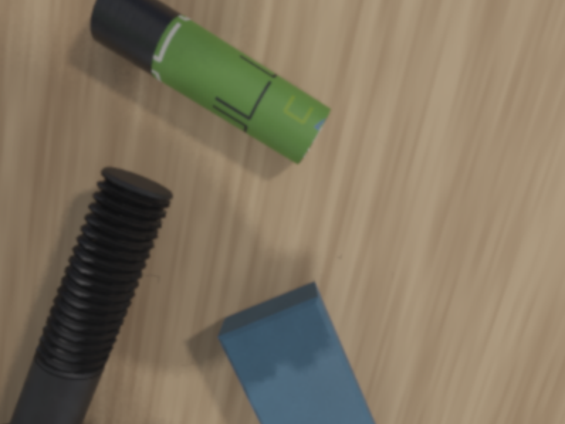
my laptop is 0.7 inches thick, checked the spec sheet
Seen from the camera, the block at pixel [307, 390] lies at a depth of 5 inches.
